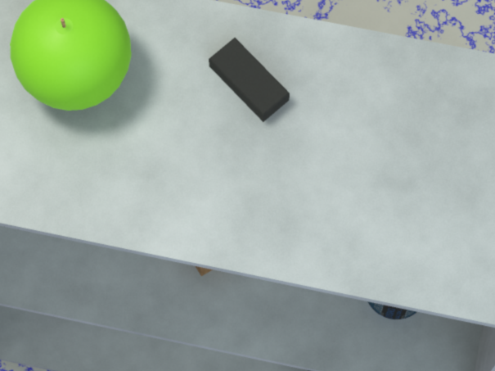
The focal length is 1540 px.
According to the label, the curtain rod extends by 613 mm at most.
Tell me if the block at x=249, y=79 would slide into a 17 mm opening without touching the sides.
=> no
